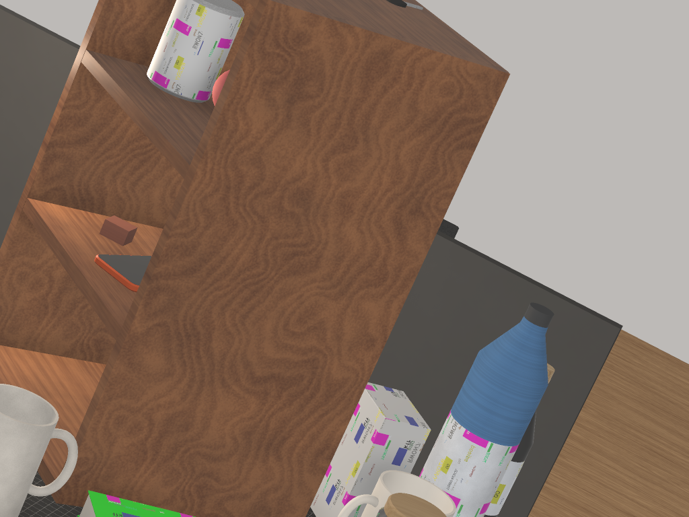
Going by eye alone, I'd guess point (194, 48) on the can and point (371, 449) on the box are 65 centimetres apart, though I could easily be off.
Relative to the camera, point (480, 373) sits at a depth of 239 centimetres.
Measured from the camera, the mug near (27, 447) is 204 centimetres away.
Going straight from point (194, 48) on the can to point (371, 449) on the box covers 48 centimetres.
